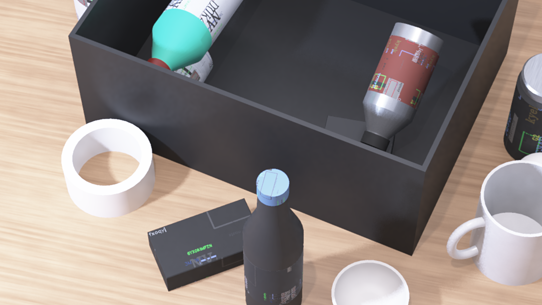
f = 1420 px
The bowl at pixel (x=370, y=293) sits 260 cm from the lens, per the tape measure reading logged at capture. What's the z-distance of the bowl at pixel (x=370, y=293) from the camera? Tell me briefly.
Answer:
260 cm.
